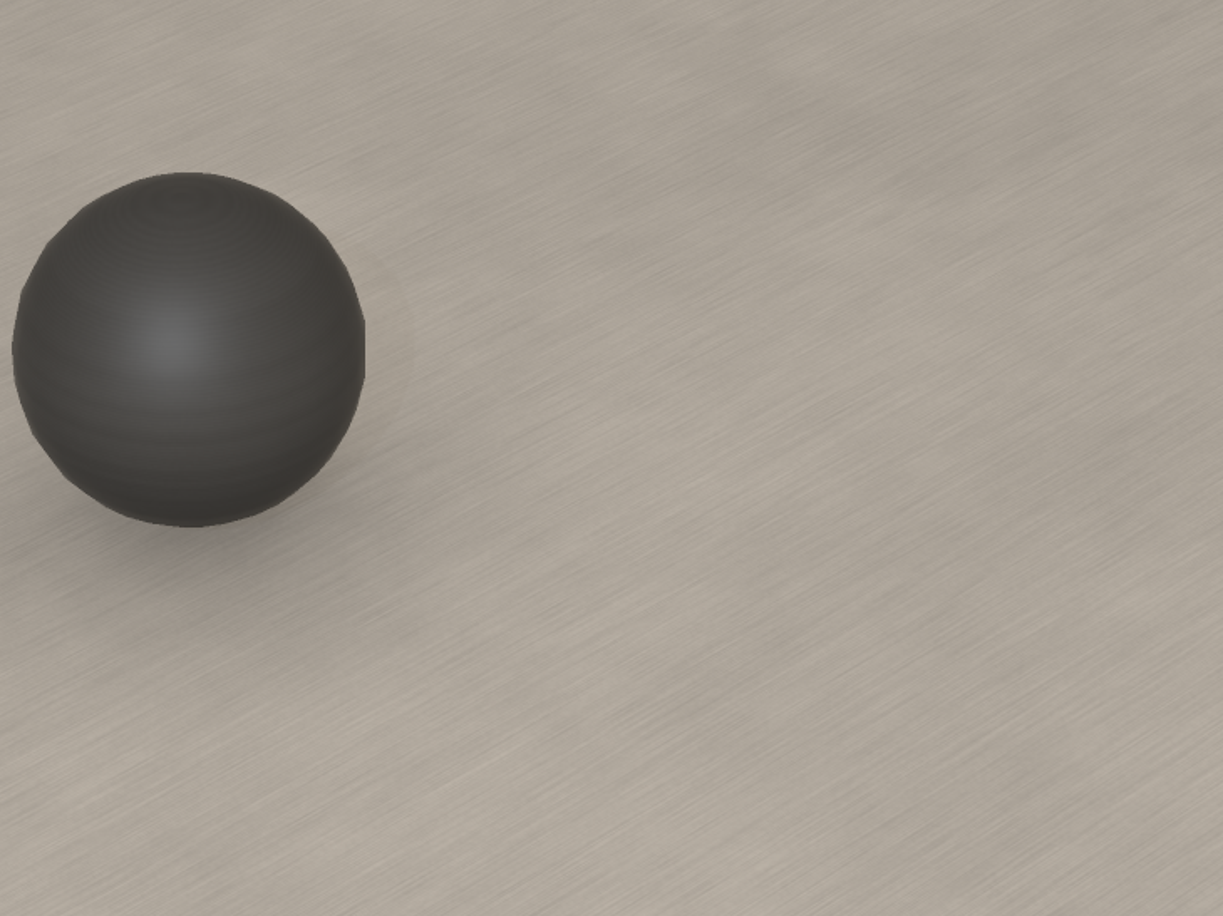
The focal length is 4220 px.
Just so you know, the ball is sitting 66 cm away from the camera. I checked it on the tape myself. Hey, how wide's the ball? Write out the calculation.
Distance = 66.0 cm (given)
Endpoints: (12, 349), (364, 349)
Apparent size = 364 − 12 = 352 px
Actual size = distance × apparent size ÷ focal length = 66.0 × 352 ÷ 4220 = 5.5 cm
